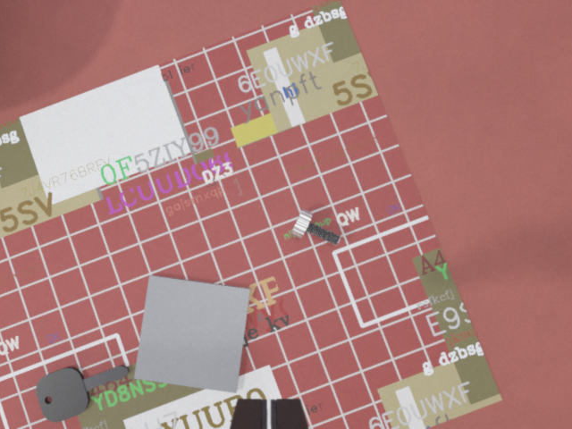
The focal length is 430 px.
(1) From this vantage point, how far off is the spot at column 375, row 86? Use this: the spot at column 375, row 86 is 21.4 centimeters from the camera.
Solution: Using the given value, 21.4 centimeters.
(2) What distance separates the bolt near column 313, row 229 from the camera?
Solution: 19.9 centimeters.
